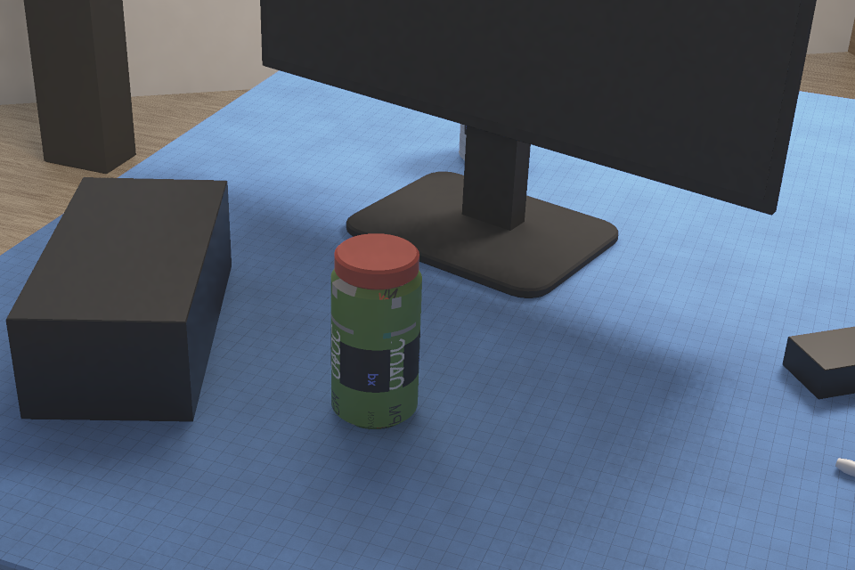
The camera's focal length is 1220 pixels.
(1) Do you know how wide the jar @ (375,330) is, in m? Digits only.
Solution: 0.061
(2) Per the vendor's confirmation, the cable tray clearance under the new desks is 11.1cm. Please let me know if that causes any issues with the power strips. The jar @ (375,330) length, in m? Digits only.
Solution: 0.139
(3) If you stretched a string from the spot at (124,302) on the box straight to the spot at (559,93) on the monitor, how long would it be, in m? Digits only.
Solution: 0.413
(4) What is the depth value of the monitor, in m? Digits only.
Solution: 1.044
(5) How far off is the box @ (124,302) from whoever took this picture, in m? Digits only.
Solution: 0.86
